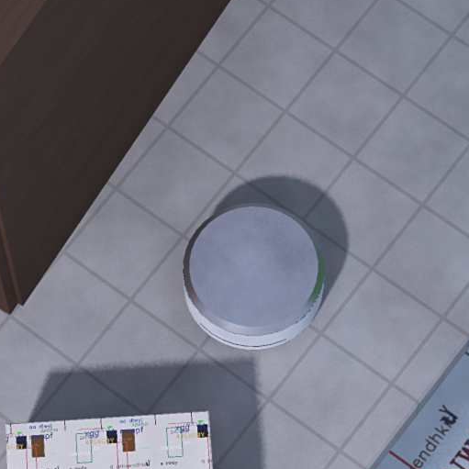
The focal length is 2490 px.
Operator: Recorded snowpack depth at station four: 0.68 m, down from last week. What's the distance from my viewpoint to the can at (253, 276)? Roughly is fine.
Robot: 1.5 m
